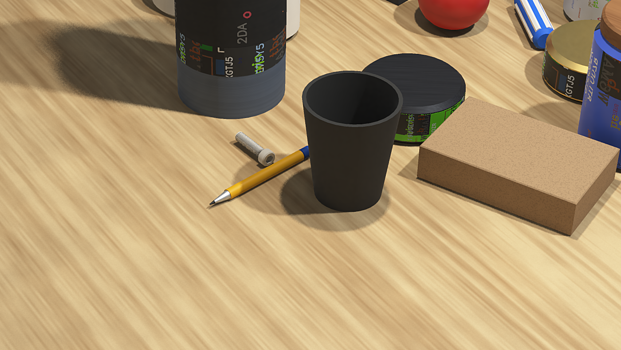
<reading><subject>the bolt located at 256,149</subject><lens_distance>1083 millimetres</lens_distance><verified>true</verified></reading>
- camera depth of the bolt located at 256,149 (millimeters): 1083
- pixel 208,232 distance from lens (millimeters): 1016
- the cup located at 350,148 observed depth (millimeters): 993
